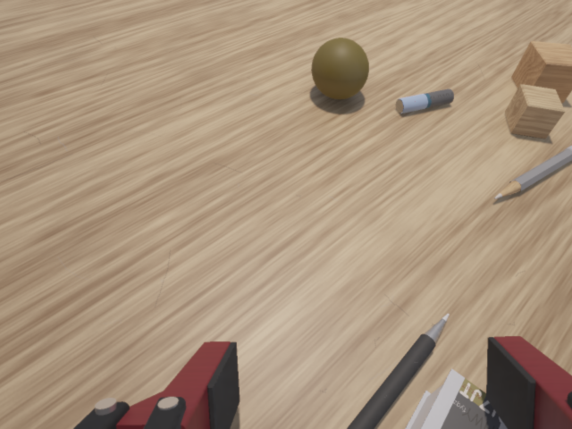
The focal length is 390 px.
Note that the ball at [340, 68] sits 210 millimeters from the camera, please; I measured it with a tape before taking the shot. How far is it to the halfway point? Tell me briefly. Going by the figure you gave, it's 105 millimeters.
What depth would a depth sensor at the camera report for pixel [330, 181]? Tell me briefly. It's 193 millimeters away.
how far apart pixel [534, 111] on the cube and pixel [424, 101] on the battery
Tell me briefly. It comes to 60 millimeters.
